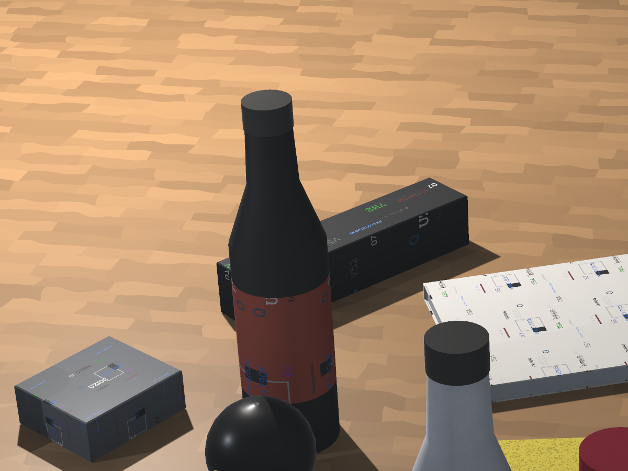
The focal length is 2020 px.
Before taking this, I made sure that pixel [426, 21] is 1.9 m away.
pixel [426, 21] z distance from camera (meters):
1.9
